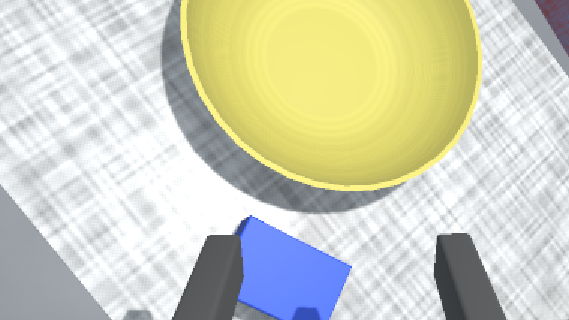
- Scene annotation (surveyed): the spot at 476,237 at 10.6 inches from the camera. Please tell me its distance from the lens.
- That's 10.6 inches.
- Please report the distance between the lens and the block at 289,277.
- The depth is 8.6 inches.
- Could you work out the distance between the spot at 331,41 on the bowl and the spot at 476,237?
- It comes to 4.9 inches.
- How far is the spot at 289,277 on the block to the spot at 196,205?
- I get 2.1 inches.
